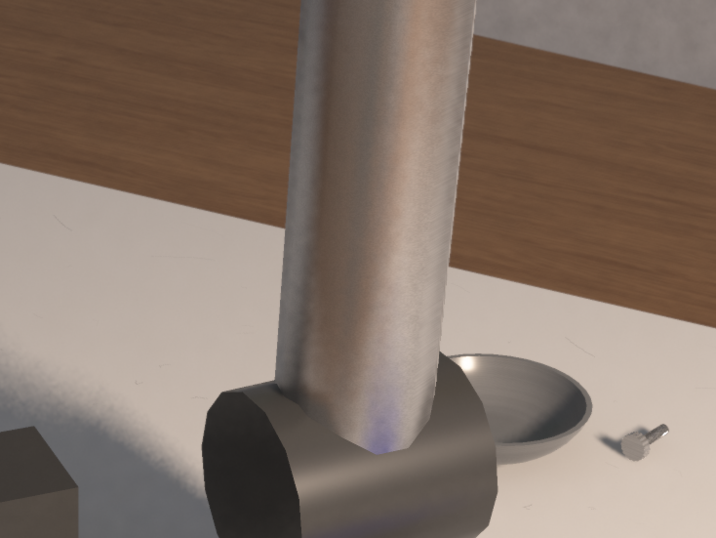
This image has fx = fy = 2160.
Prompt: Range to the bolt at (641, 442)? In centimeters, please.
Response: I'd say 108.3 centimetres.

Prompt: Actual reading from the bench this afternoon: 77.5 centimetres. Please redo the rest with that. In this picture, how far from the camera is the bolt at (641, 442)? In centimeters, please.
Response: Depth: 77.5 centimetres.

